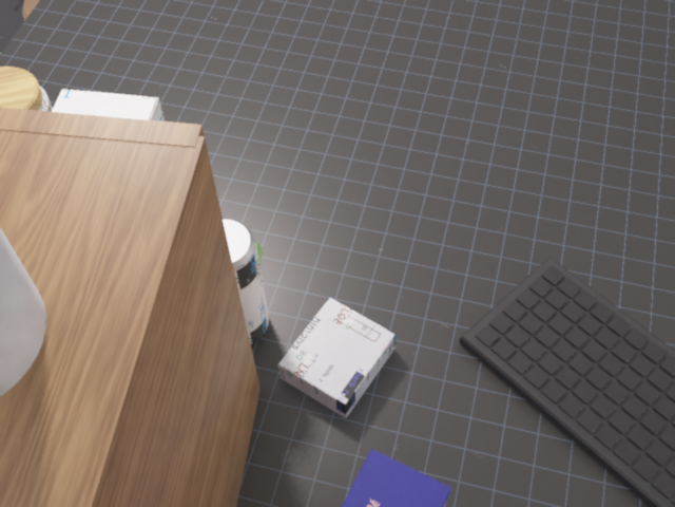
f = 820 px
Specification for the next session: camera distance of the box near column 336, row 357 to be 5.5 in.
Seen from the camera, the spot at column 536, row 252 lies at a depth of 32.1 in.
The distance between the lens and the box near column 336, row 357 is 28.4 in.
